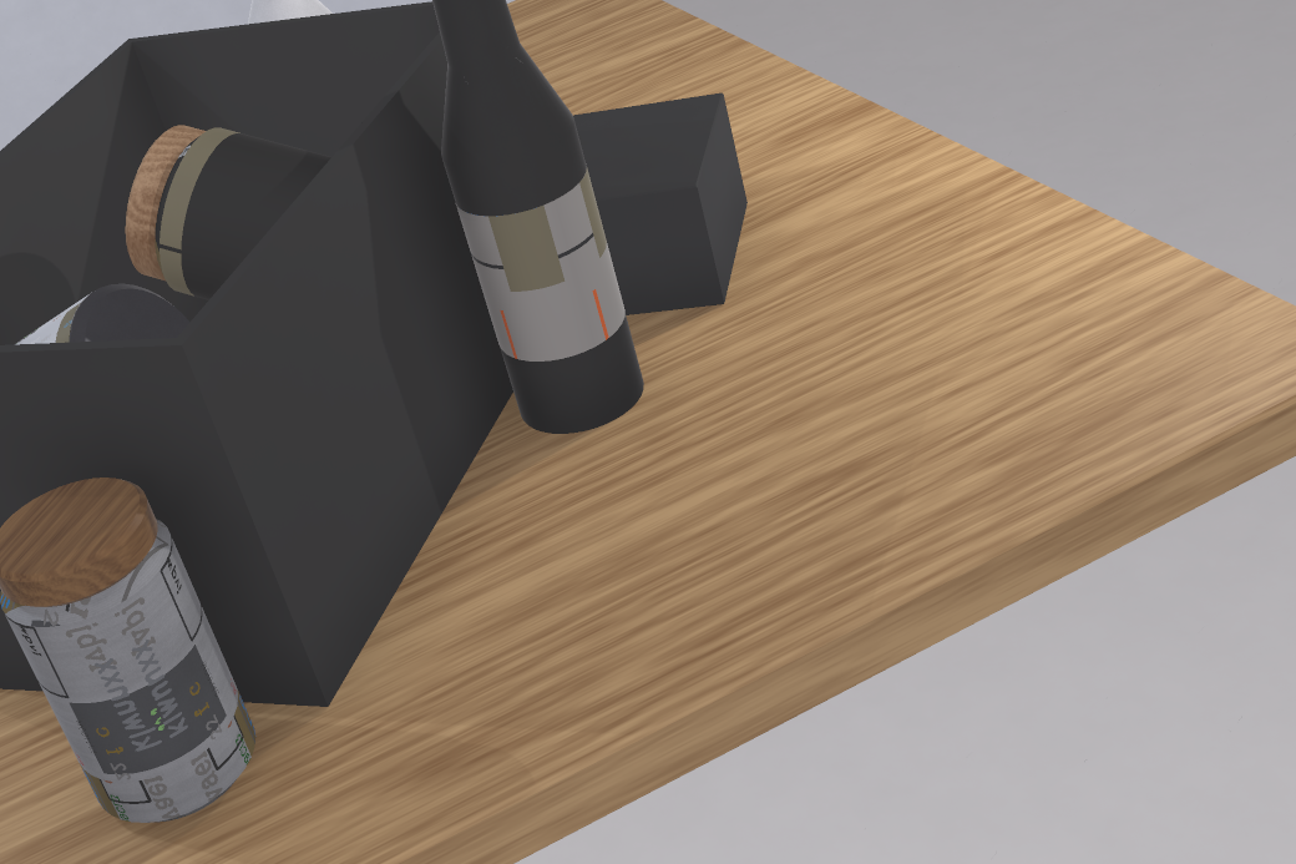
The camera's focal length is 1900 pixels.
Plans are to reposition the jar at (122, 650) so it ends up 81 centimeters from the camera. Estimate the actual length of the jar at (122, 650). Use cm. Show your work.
Depth ≈ 70.1 cm
Edge pixels: (46, 492), (203, 806)
Apparent size = √((203 − 46)² + (806 − 492)²) = 351 px
Physical size = depth × apparent size ÷ focal length = 70.1 × 351 ÷ 1900 = 13.0 cm
